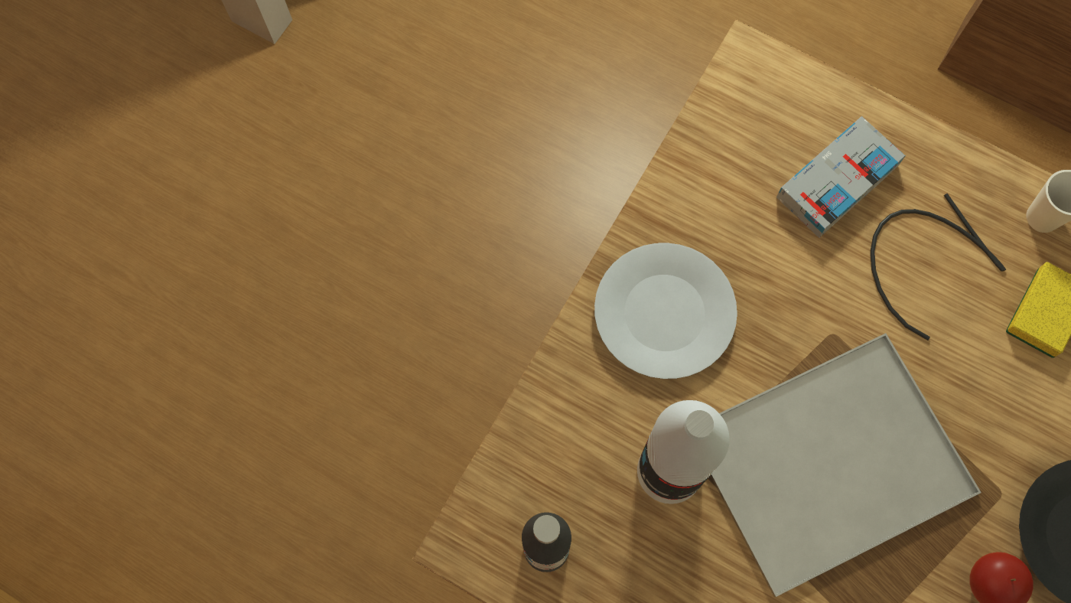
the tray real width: 1 foot
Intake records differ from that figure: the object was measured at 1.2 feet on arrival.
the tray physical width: 1.2 feet
